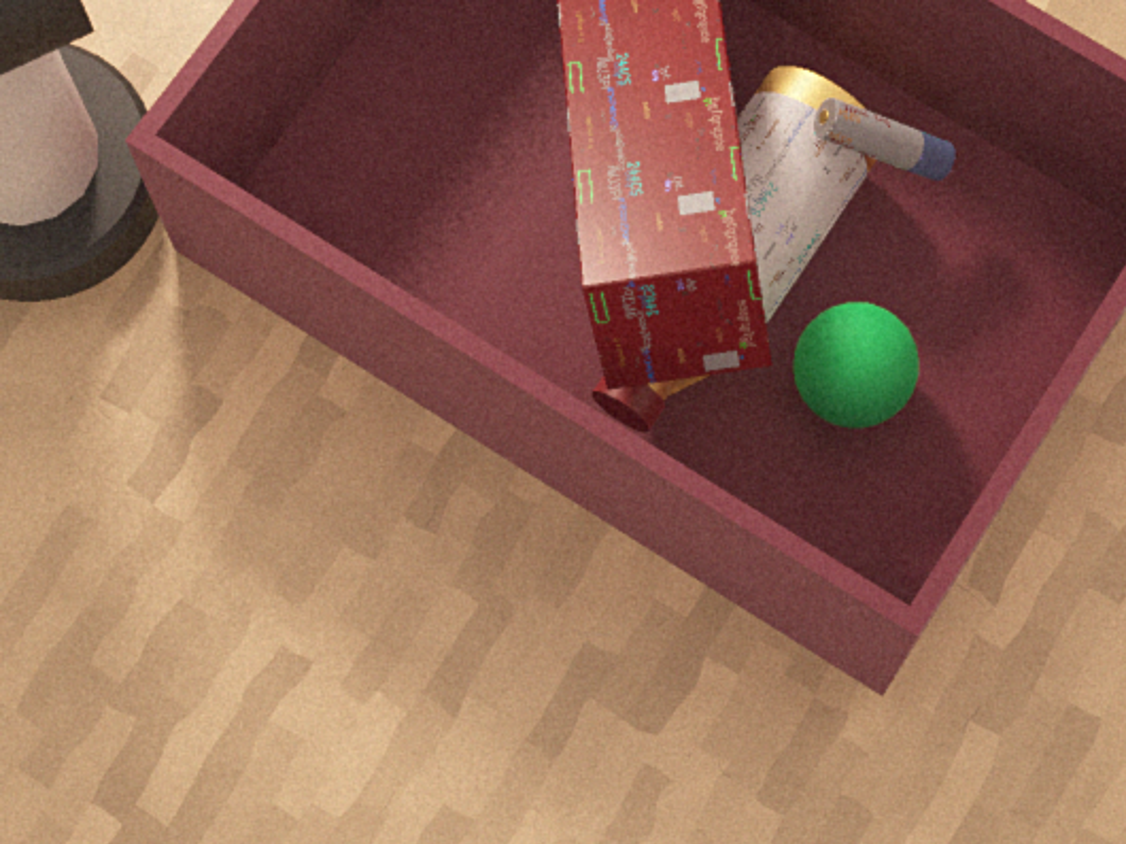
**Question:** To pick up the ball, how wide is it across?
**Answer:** It measures about 0.053 meters.

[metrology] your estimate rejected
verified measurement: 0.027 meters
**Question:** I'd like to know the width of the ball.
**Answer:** It's 0.027 meters, as stated.

